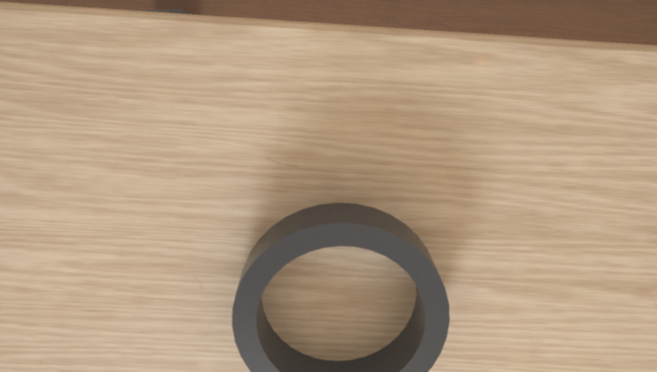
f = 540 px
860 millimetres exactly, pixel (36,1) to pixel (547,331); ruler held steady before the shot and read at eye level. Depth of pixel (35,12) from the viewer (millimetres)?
169 millimetres from the camera.
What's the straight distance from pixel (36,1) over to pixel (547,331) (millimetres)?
Straight line: 860 millimetres.
